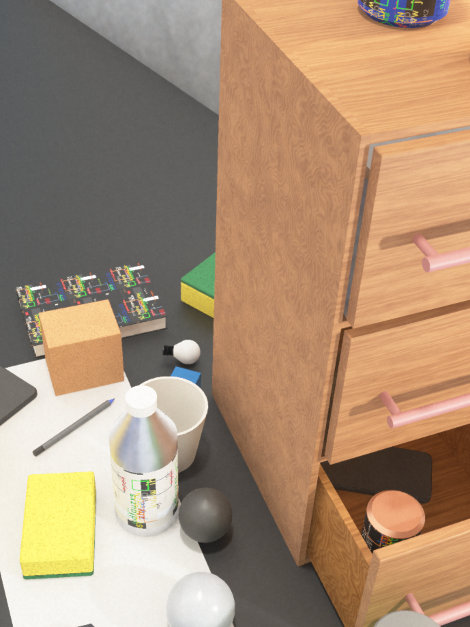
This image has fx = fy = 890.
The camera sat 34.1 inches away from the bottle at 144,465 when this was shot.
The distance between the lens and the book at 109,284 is 48.1 inches.
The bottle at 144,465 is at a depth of 34.1 inches.
